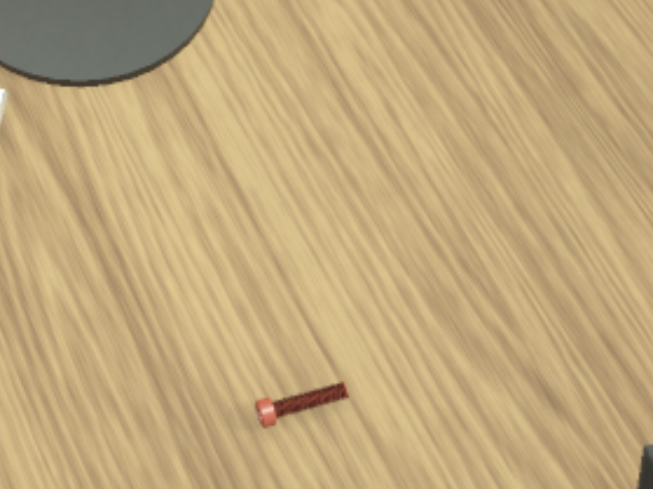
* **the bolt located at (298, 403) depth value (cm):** 27.7
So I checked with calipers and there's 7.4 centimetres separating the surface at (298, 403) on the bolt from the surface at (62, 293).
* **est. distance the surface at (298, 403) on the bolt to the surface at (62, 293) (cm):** 7.4
